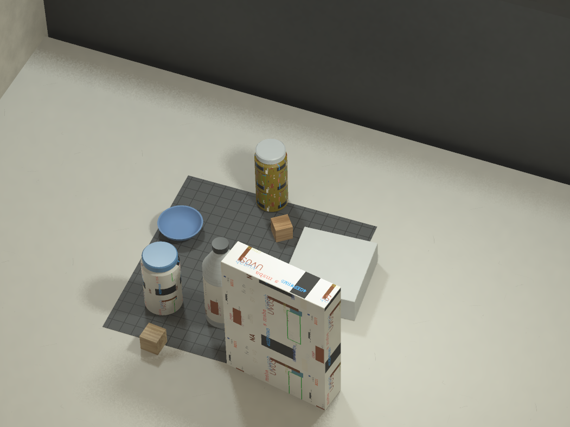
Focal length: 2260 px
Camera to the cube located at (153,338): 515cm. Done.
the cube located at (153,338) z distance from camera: 515cm
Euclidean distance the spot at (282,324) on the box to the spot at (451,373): 45cm
